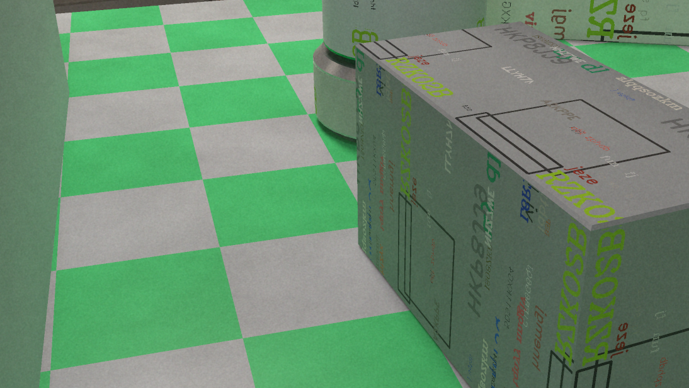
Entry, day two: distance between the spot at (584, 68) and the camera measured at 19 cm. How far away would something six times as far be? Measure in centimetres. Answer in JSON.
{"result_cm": 114}
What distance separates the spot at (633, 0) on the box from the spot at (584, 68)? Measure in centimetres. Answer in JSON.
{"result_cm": 20}
